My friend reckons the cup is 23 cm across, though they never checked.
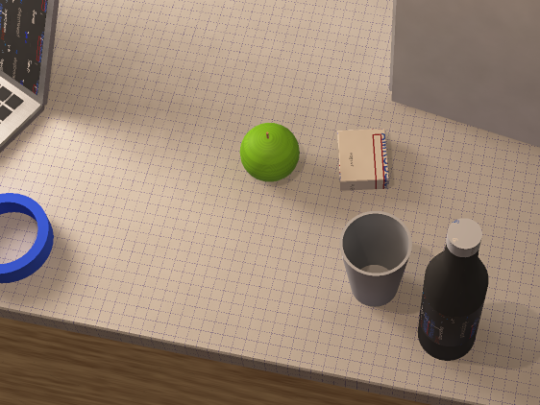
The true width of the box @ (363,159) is 5 cm.
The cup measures 7 cm across.
